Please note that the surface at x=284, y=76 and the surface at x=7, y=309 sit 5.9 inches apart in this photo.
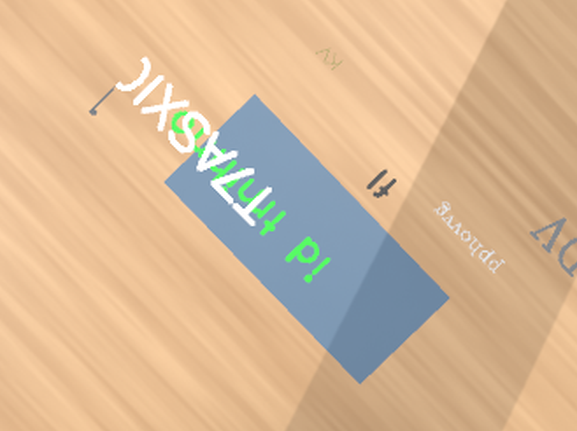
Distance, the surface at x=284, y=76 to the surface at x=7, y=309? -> 5.9 inches
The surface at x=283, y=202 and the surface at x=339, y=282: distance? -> 1.6 inches
